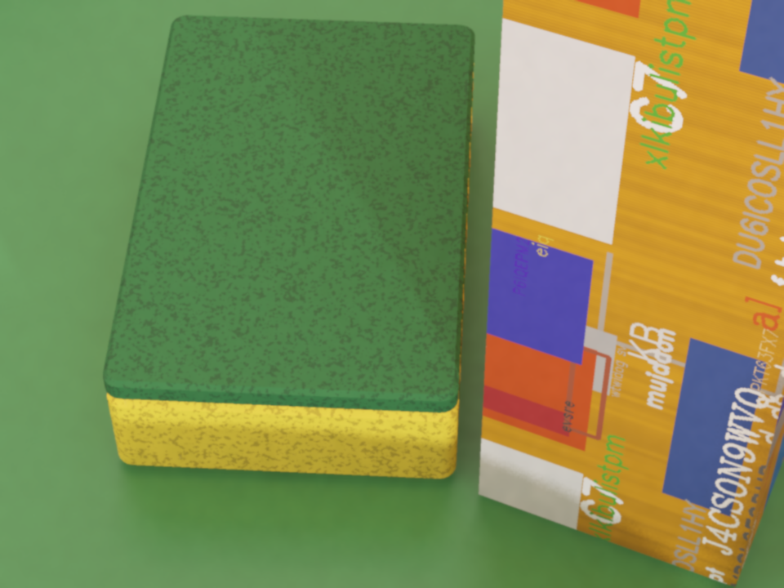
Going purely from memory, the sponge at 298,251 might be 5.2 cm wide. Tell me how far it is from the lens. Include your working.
Actual size: about 7.3 cm
Endpoints: (129, 237), (465, 252)
Size in the image = sqrt((465 - 129)^2 + (252 - 237)^2) = 336 px
Focal length: about 1910 px
Depth = focal length * actual size / size in the image = 1910 * 7.3 / 336 = 41.5 cm
